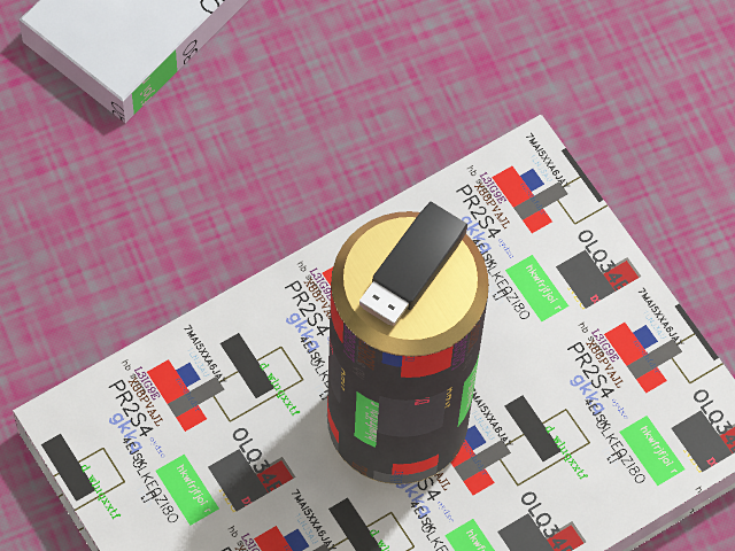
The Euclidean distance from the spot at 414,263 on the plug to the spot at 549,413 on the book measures 15.3 centimeters.
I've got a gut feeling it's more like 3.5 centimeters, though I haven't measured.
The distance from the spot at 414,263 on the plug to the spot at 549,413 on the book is 15.3 centimeters.
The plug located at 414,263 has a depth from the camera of 97 centimeters.
